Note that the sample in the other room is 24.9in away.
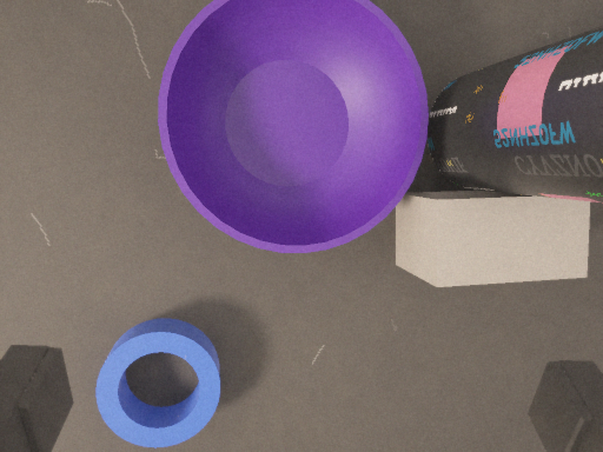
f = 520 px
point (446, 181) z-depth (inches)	9.5
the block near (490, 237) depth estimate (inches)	7.8
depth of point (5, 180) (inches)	8.3
